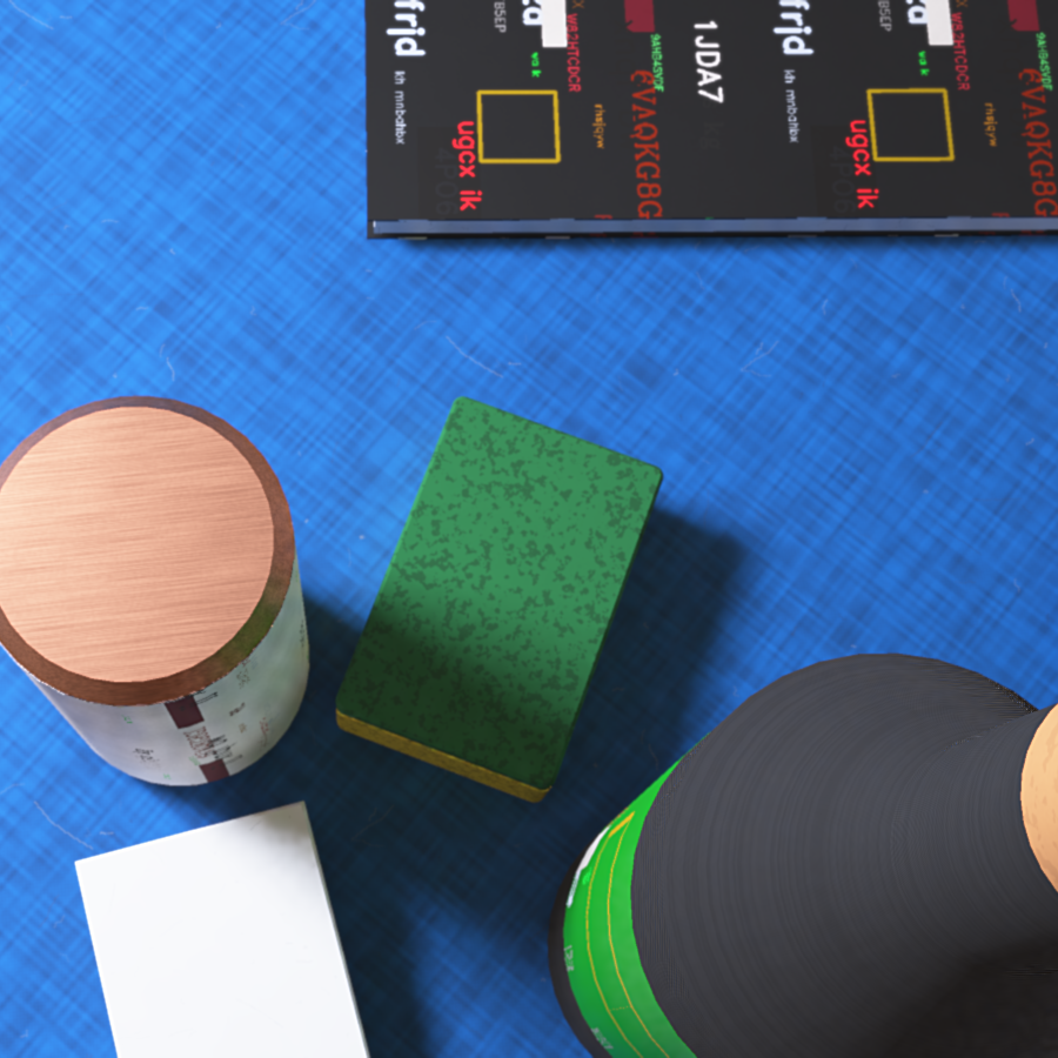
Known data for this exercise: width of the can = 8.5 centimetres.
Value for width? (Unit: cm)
8.5 centimetres wide.
